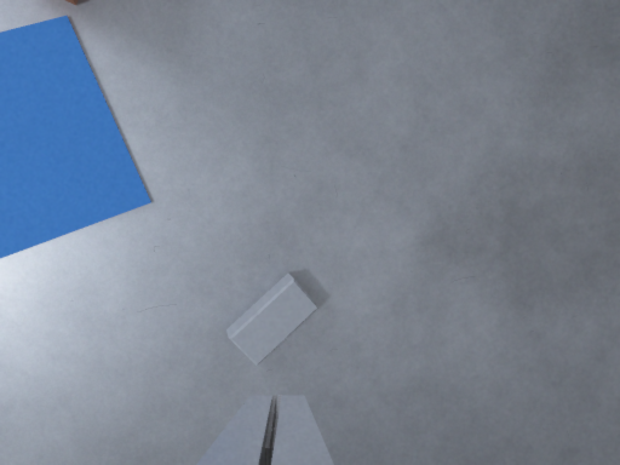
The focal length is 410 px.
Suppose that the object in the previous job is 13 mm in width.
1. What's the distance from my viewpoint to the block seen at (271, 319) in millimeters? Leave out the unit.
248
